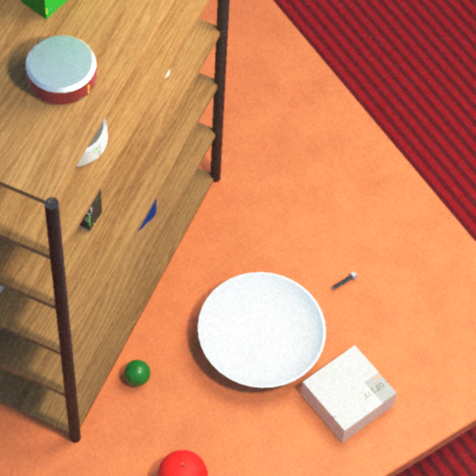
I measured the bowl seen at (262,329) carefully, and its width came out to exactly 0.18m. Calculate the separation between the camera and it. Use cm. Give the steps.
Real size = 18.0 cm (your figure)
Edge pixels: (218, 286), (304, 373)
Apparent size = sqrt((304 - 218)**2 + (373 - 286)**2) = 122 px
Focal length ~ 1770 px
Distance from the camera = focal length * real size / apparent size = 1770 * 18.0 / 122 = 261.1 cm
